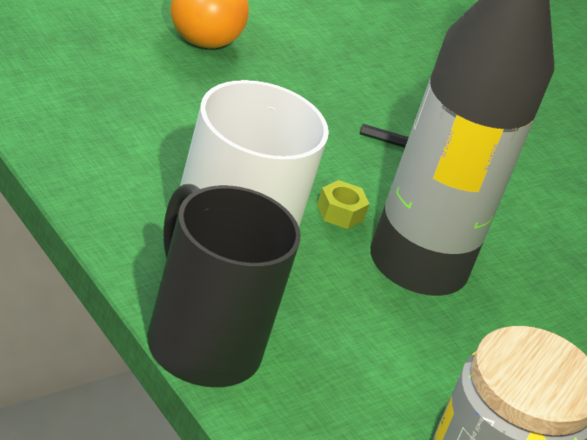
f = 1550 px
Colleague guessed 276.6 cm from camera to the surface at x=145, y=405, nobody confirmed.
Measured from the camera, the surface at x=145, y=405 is 204.7 cm away.
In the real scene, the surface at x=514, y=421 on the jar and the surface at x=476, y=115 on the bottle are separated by 22.5 cm, point to point.
